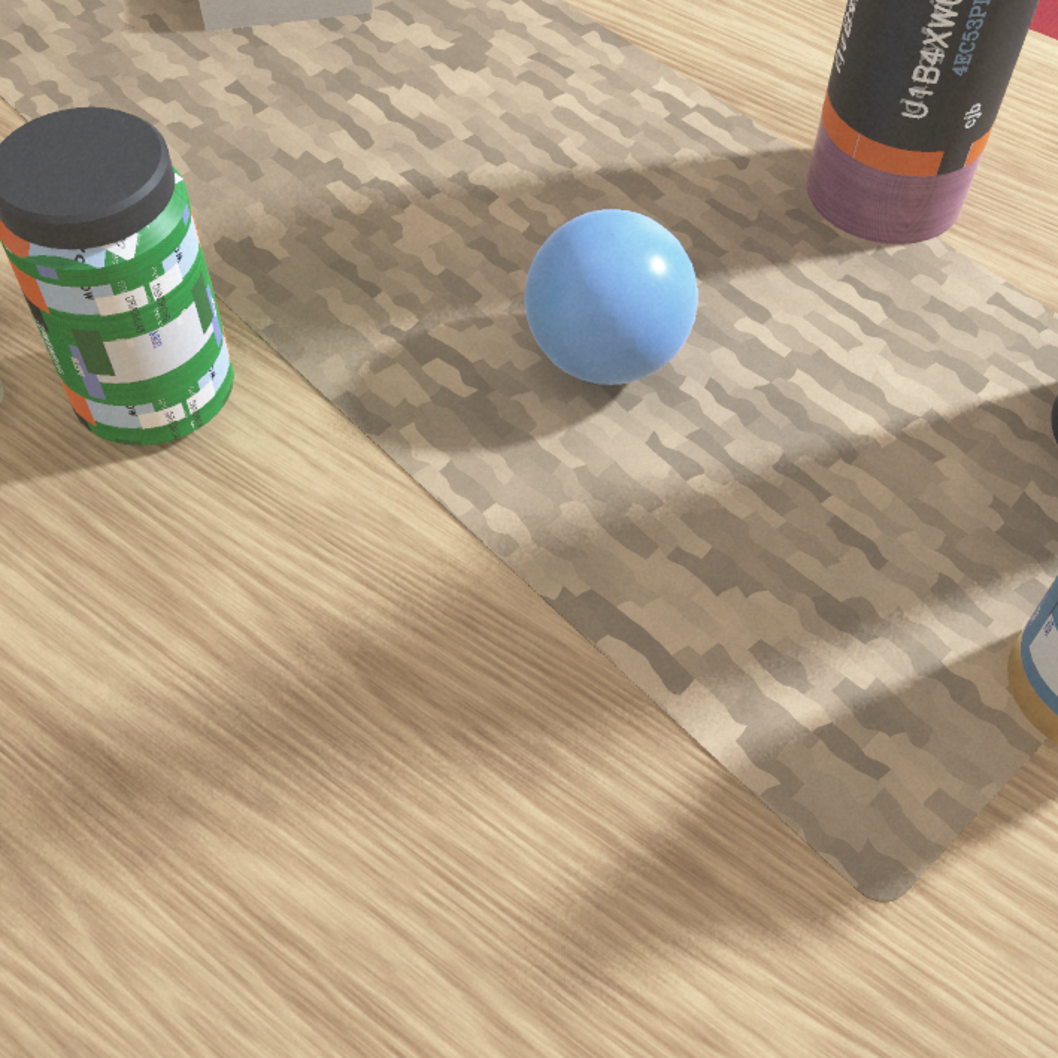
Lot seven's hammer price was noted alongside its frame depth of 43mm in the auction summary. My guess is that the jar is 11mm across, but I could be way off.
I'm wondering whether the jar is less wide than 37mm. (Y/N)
N.
